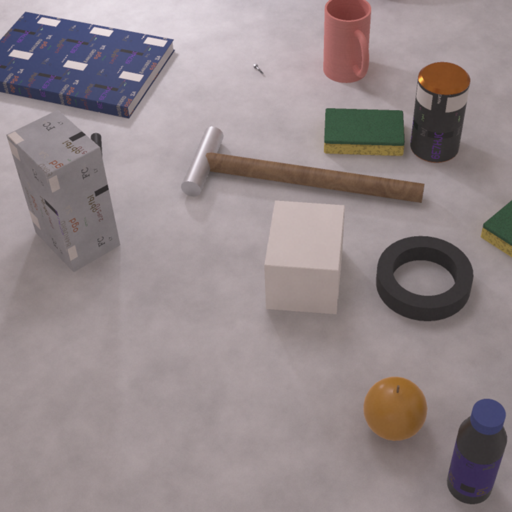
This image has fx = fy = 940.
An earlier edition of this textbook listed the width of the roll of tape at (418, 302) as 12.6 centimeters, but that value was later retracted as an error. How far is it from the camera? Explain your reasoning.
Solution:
Actual span ~ 11.0 cm
Endpoints: (377, 269), (470, 287)
Span in the image = sqrt((470 - 377)**2 + (287 - 269)**2) = 95 px
Distance from the camera = focal length * actual span / span in the image = 940 * 11.0 / 95 = 108.8 cm
